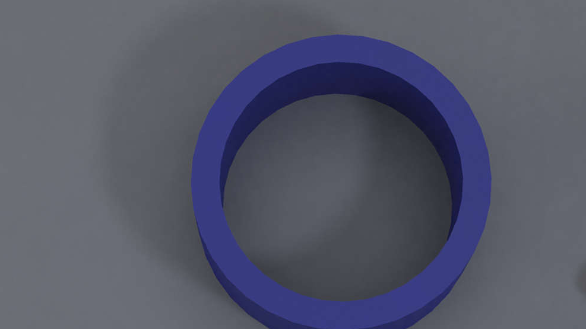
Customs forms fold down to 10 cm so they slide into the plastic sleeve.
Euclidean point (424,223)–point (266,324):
6 cm
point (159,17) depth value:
79 cm
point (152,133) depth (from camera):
78 cm
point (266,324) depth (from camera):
76 cm
